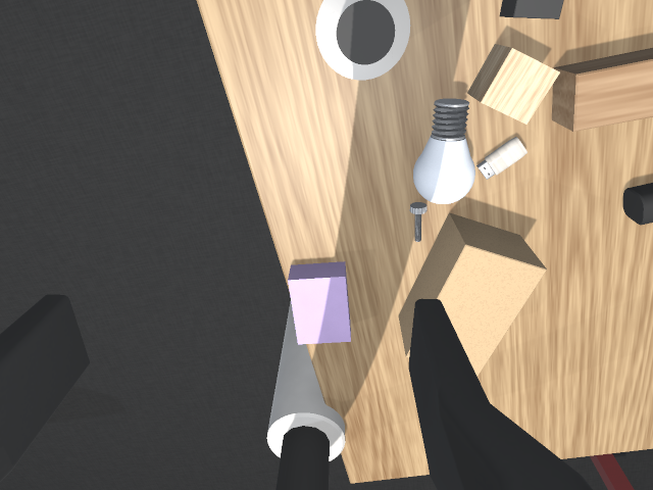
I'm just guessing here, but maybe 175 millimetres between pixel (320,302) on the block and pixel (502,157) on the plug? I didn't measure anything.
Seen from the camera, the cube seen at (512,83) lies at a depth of 305 millimetres.
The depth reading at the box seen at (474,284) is 355 millimetres.
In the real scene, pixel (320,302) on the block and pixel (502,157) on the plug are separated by 198 millimetres, point to point.
